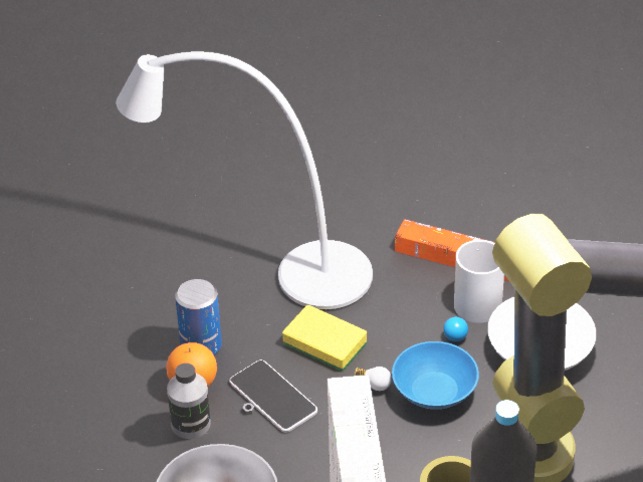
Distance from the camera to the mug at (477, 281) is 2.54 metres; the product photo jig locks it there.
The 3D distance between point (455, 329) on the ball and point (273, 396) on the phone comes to 0.28 metres.
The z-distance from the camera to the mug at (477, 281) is 2.54 metres.
